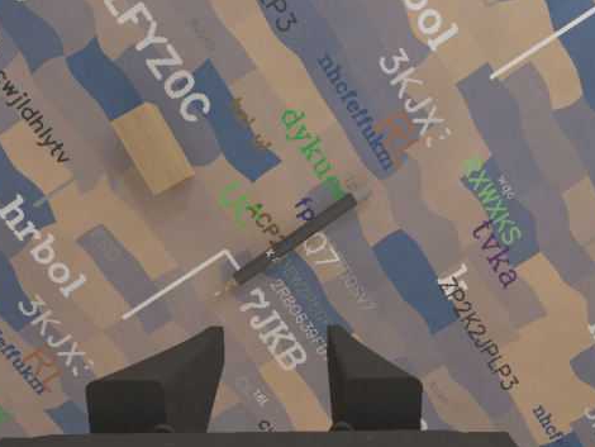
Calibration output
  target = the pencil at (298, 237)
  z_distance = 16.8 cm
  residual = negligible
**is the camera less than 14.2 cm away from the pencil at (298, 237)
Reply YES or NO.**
NO.

